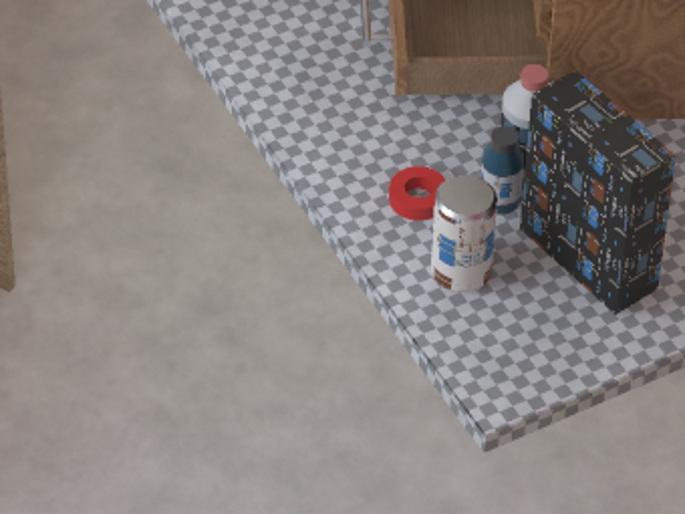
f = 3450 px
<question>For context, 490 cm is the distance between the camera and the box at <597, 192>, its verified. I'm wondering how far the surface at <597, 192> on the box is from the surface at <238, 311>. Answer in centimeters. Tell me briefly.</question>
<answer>It comes to 145 cm.</answer>
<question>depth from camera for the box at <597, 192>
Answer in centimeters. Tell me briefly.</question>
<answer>Based on your figure, 490 cm.</answer>
